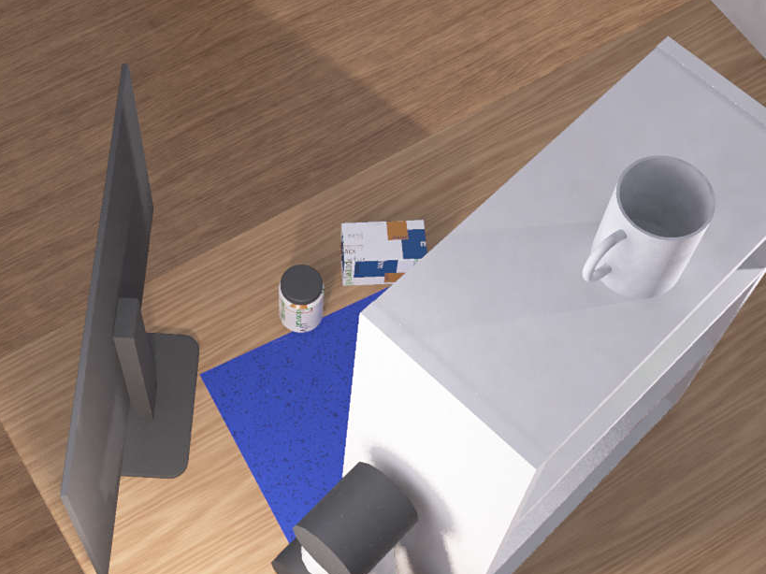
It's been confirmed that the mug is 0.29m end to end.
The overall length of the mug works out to 0.29m.
